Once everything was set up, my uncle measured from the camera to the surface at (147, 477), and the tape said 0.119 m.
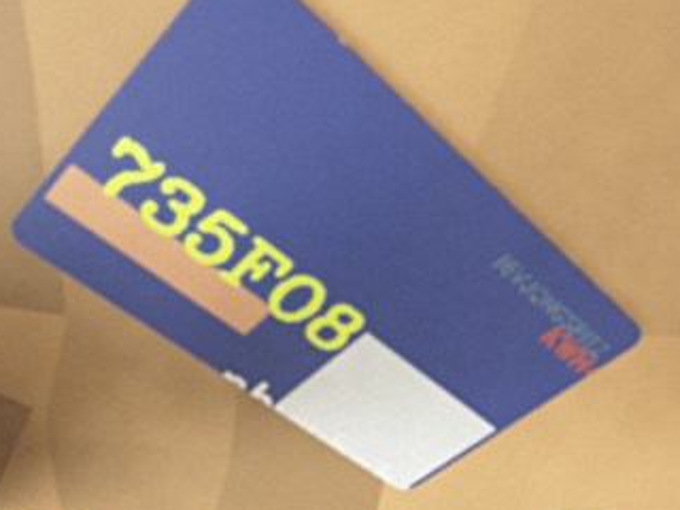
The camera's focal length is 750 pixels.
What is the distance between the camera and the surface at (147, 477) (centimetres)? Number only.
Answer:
11.9
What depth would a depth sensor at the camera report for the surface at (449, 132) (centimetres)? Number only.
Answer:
8.7
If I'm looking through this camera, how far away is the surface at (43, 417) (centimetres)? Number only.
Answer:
11.1
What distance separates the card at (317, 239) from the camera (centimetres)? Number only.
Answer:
9.4
